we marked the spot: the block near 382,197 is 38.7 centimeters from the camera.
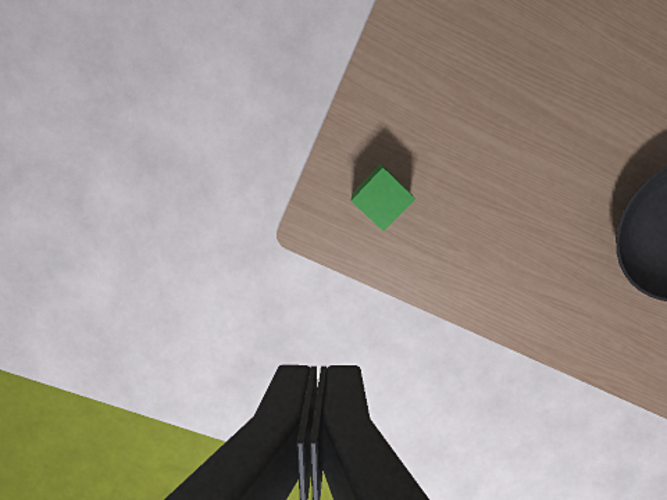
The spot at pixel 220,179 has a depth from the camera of 43.6 centimeters.
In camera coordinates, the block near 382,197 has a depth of 38.7 centimeters.
